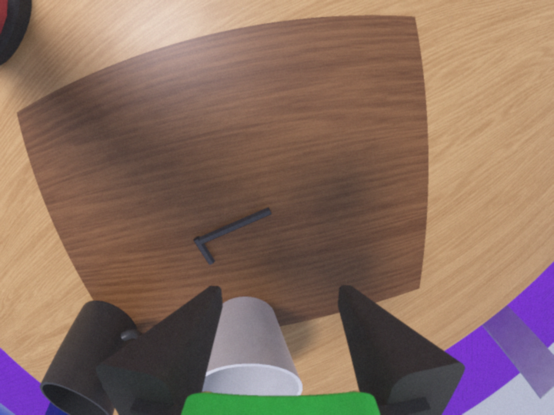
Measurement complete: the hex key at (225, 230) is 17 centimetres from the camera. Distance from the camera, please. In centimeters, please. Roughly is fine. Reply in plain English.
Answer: From what you told me, 17 centimetres.
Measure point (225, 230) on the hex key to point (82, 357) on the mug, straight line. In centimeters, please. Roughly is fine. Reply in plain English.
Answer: Straight line: 13 centimetres.
